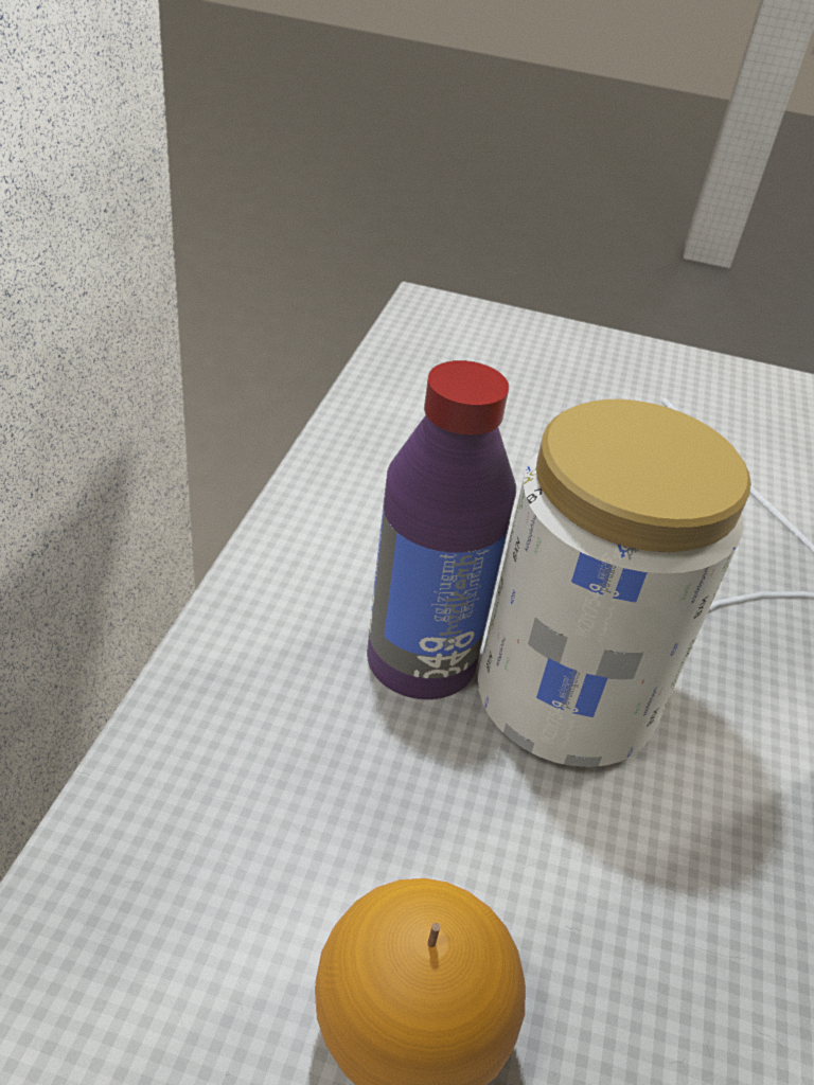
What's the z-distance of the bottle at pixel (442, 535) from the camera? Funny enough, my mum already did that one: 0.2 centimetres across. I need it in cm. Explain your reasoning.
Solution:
0.2 centimetres can't be right, so I'll go by the picture.
Actual span ≈ 5.0 cm
Opposite edges: (381, 516), (504, 543)
Apparent span = √((504 − 381)² + (543 − 516)²) = 126 px
Focal length ≈ 950 px
Distance from the camera = focal length × actual span ÷ apparent span = 950 × 5.0 ÷ 126 = 37.7 cm
